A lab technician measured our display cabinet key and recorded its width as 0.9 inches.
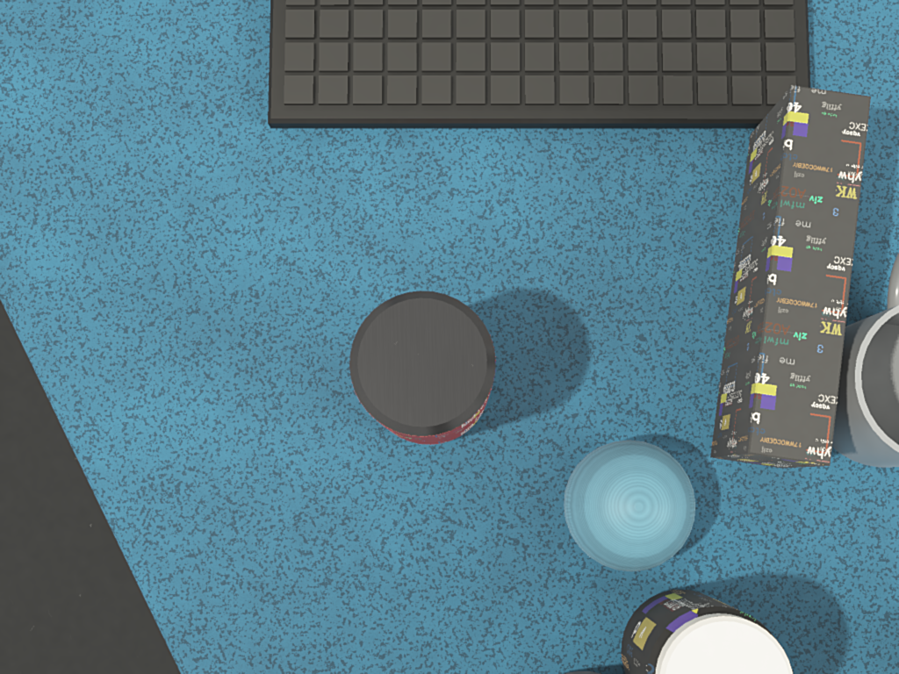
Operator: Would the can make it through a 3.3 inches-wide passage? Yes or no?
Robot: yes
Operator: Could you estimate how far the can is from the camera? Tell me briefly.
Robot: Estimated at 20.9 inches.
